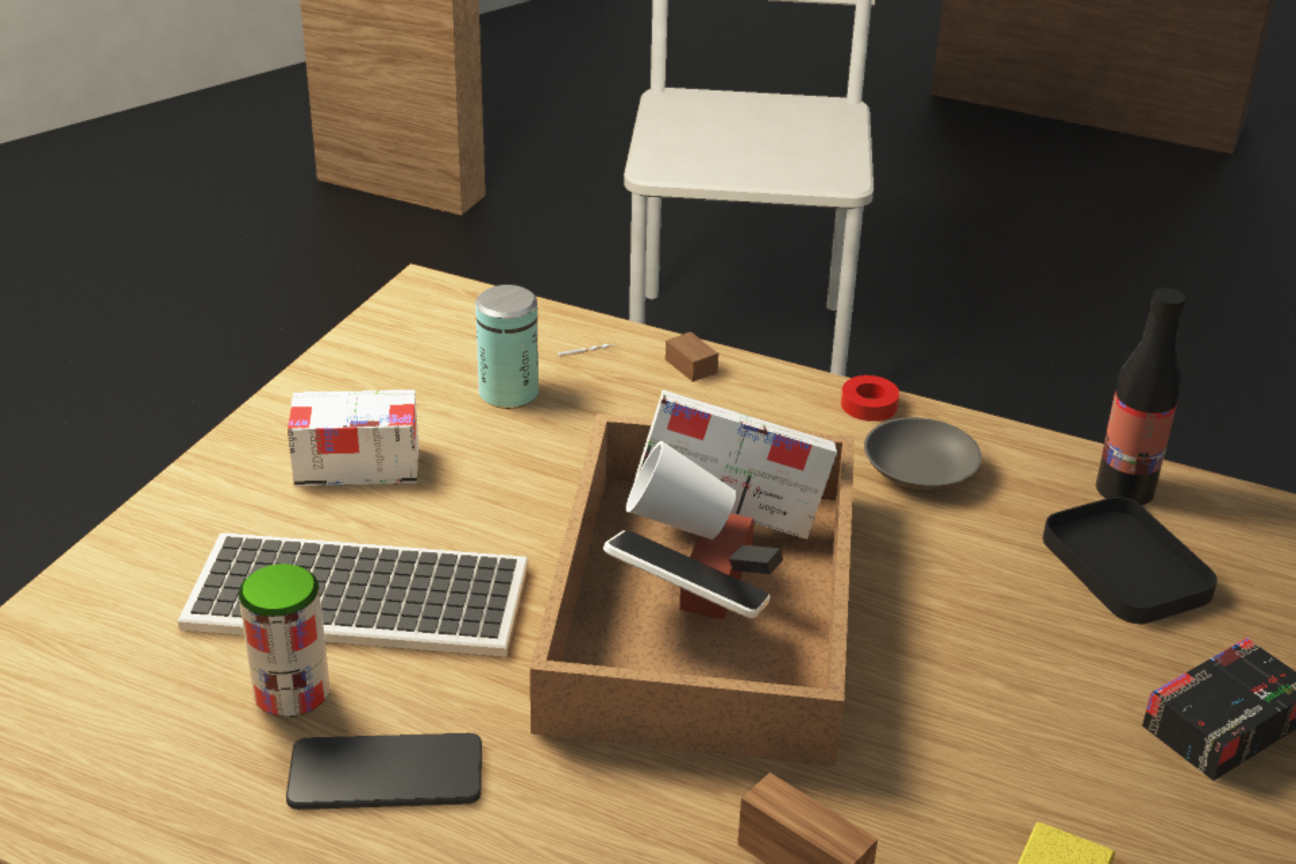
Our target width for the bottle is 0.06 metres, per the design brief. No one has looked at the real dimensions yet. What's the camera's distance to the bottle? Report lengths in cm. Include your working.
Real size ≈ 5.8 cm
Opposite edges: (1117, 388), (1176, 401)
Size in pixels = √((1176 − 1117)² + (401 − 388)²) = 60 px
Focal length ≈ 1700 px
Distance = focal length × real size ÷ size in pixels = 1700 × 5.8 ÷ 60 = 164.3 cm
